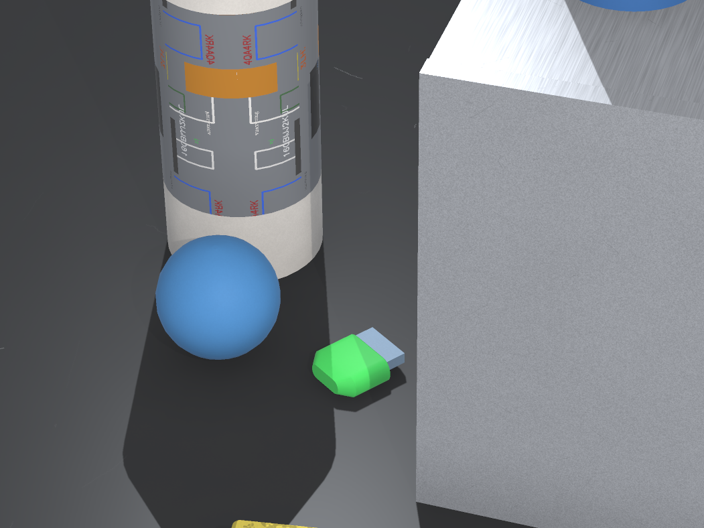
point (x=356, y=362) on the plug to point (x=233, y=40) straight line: 15.4 cm
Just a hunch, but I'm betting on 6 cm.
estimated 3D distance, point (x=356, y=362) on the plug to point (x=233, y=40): 15.4 cm
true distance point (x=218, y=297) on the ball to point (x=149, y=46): 28.9 cm
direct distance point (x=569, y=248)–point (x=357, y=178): 30.7 cm
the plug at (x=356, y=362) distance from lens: 107 cm
